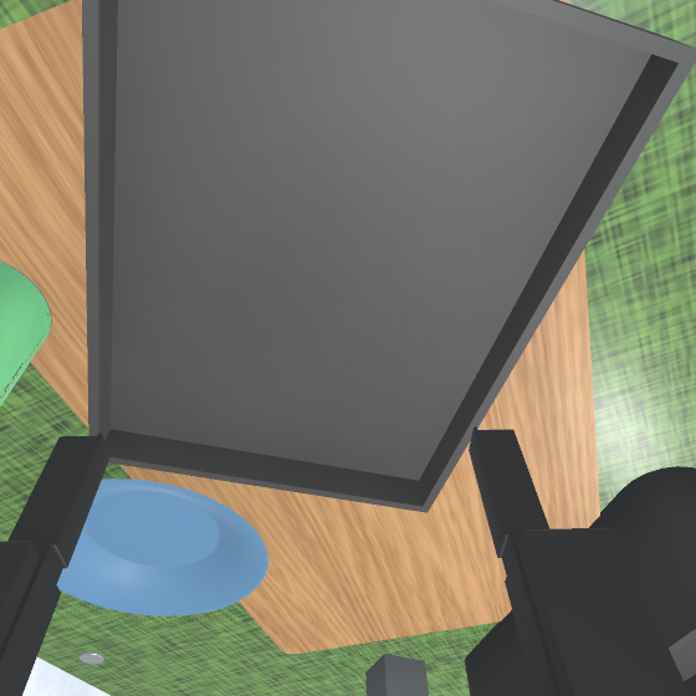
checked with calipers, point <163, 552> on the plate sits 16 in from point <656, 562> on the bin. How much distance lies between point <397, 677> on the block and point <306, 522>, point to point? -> 11.2 in
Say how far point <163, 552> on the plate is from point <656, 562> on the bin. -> 16 in
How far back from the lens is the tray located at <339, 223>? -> 12.3 in
